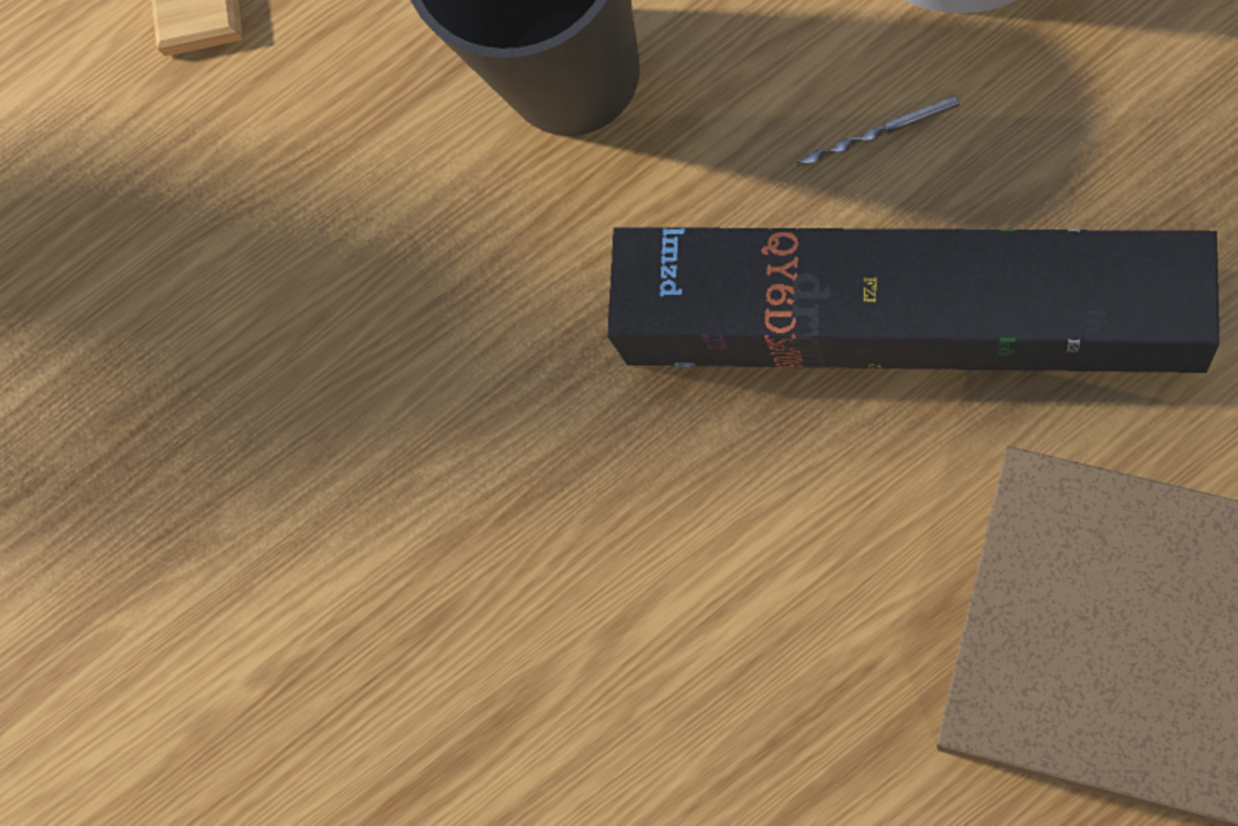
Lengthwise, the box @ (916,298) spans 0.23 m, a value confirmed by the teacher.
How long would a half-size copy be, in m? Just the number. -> 0.115
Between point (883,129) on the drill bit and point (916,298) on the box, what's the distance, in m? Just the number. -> 0.097
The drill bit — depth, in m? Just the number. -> 0.911
